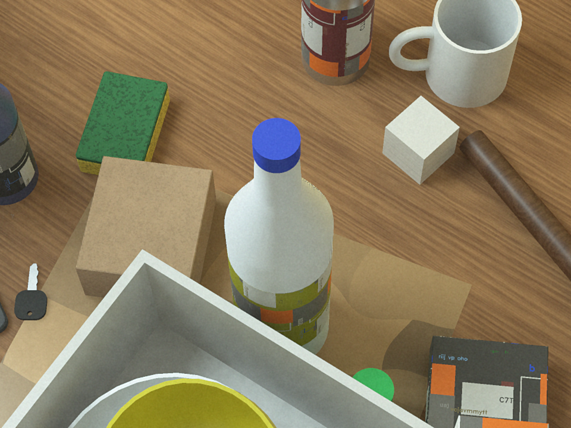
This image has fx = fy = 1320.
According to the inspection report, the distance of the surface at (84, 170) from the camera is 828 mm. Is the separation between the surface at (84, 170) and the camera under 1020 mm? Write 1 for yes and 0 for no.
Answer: 1
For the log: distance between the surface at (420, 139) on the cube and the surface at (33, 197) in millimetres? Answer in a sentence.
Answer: The distance from the surface at (420, 139) on the cube to the surface at (33, 197) is 243 mm.
